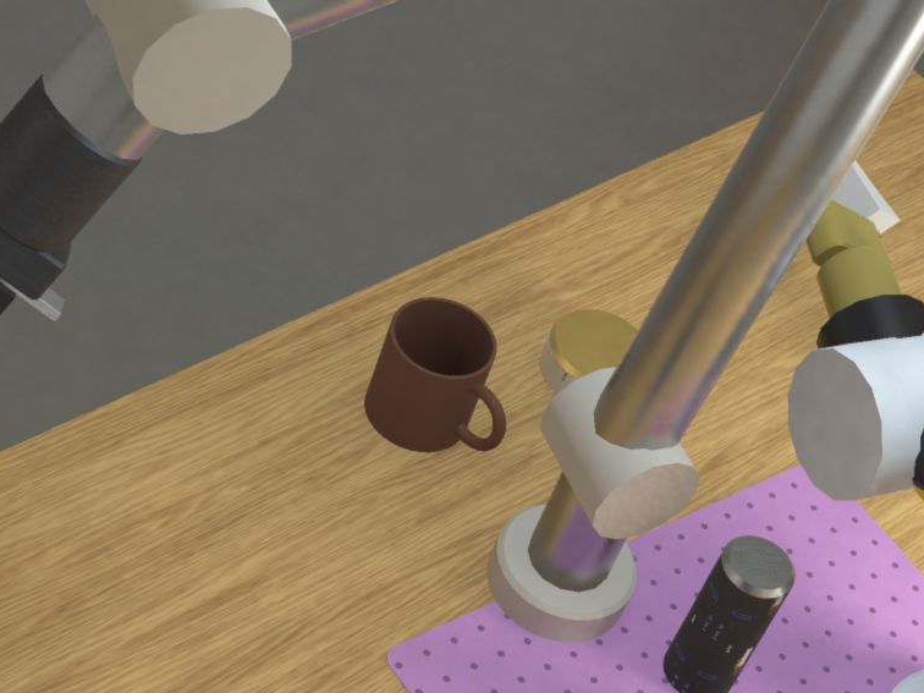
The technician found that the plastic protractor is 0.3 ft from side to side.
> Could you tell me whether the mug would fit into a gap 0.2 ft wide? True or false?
False
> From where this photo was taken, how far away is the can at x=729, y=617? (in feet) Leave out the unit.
5.2
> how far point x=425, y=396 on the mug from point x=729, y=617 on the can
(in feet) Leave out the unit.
0.9
